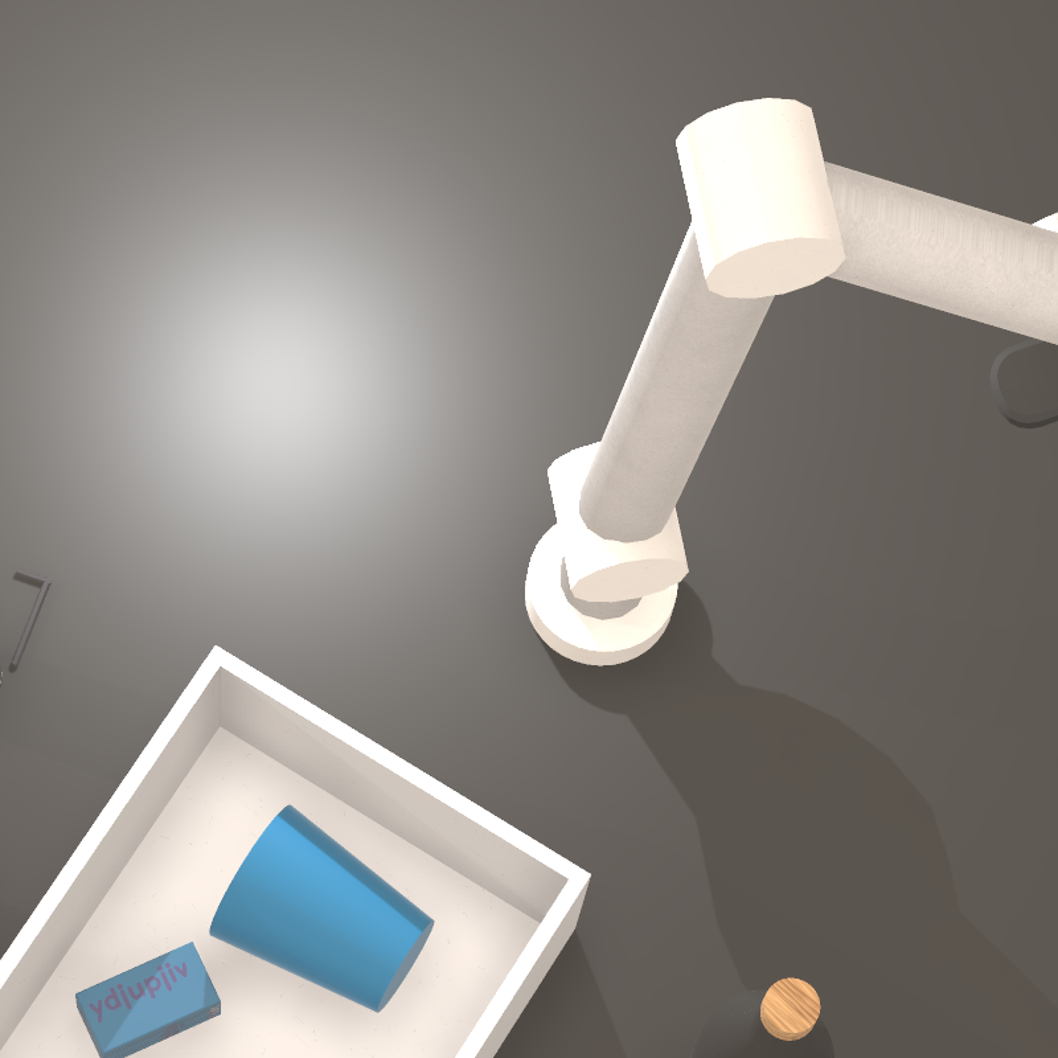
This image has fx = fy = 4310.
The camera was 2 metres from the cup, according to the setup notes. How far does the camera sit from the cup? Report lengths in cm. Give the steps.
Distance: about 200.0 cm, as given
No estimate is needed, so the answer is 200.0 cm.
